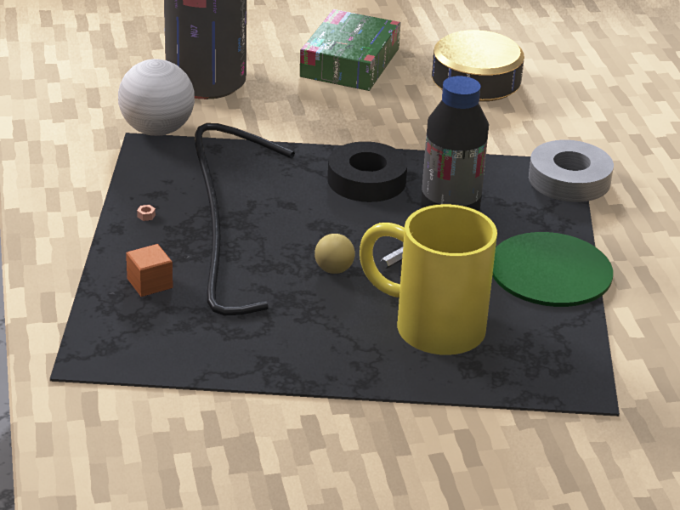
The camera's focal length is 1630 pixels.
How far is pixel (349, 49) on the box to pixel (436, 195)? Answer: 25 centimeters
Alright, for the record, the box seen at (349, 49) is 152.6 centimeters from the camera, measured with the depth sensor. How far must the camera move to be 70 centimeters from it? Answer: 82.6 centimeters
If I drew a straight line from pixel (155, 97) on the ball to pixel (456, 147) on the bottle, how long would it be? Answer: 27 centimeters
